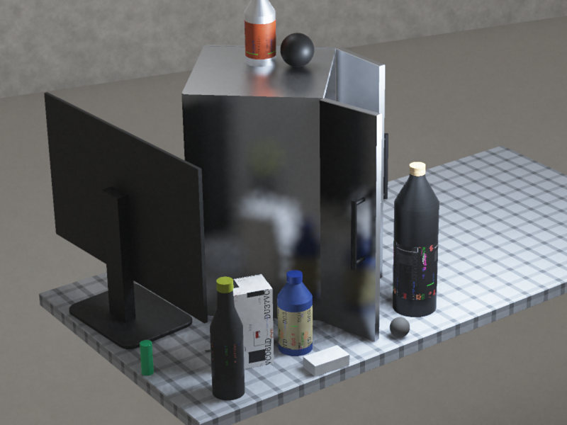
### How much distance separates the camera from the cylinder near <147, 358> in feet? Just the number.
9.9

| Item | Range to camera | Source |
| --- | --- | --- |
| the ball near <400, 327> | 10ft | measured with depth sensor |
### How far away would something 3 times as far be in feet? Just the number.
30

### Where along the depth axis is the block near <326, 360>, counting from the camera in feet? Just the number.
9.7

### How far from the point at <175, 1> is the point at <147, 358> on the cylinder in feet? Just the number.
11.6

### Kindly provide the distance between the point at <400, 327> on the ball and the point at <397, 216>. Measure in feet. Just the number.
0.7

